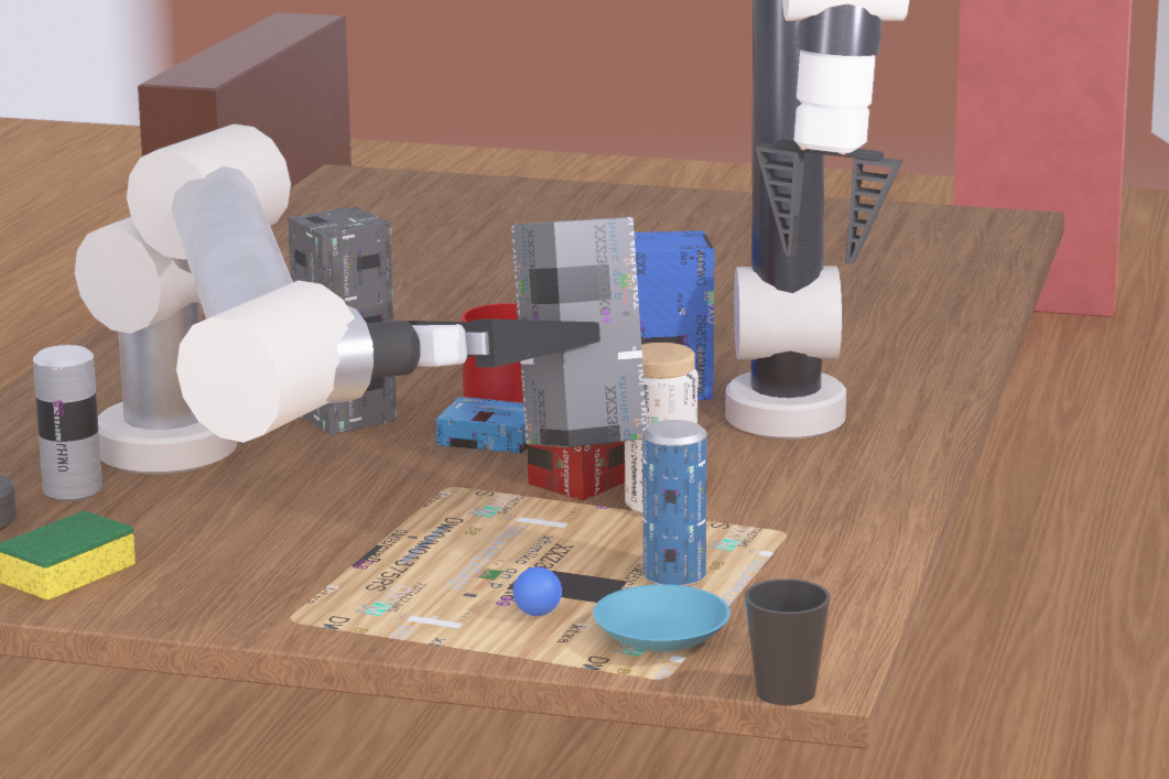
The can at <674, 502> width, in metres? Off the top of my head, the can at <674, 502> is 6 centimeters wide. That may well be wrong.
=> approx. 0.05 metres
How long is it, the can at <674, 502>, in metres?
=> approx. 0.14 metres
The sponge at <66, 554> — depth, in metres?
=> approx. 2.25 metres
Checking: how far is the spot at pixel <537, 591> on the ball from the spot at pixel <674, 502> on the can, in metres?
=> approx. 0.14 metres
